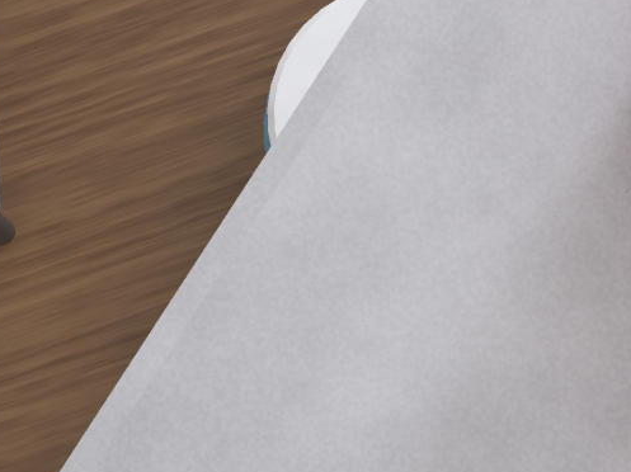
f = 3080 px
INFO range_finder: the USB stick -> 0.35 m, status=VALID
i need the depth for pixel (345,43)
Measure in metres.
0.456
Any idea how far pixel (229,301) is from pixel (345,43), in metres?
0.042
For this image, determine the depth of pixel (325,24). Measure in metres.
0.796
